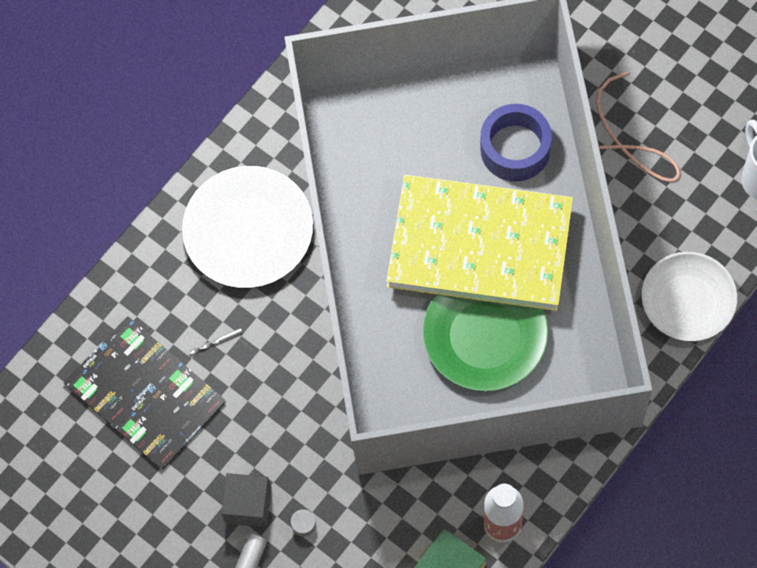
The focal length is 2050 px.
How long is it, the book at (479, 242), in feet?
The longest visible dimension of the book at (479, 242) is 0.8 ft.
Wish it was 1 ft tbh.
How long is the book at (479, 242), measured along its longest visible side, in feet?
The true length of the book at (479, 242), not its pixel size, is 0.8 ft.
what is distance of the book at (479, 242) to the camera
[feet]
Along the camera's viewing axis, the book at (479, 242) is 9.5 ft out.
